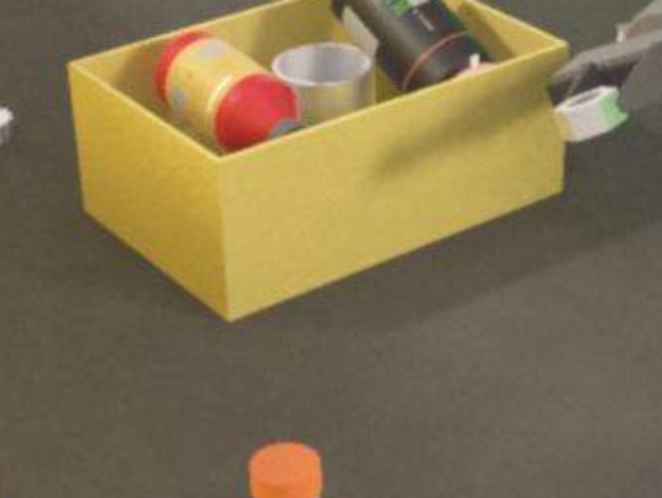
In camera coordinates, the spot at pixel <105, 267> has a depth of 127 centimetres.
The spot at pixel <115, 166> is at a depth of 128 centimetres.
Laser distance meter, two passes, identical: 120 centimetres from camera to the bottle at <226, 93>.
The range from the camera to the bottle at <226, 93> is 120 centimetres.
